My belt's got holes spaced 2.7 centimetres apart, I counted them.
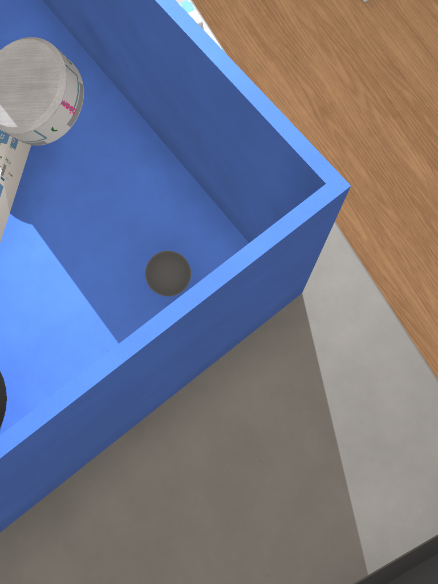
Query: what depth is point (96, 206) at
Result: approx. 46 centimetres
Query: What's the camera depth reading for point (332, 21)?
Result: approx. 155.3 centimetres
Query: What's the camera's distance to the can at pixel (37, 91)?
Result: approx. 40.2 centimetres
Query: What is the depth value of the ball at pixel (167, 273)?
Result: approx. 40 centimetres
